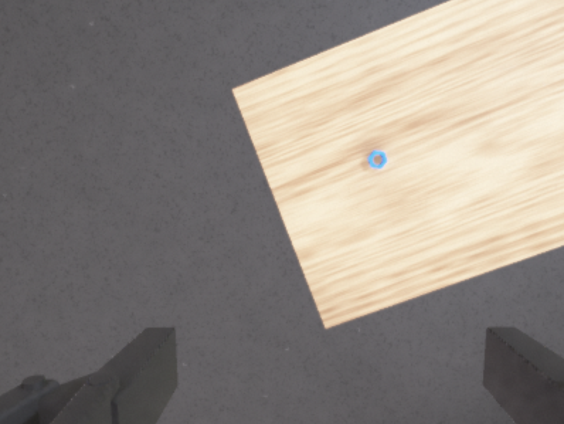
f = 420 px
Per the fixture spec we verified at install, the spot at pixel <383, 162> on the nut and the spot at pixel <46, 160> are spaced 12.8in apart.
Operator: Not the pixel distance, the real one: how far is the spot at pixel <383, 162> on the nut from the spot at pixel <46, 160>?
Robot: 12.8in
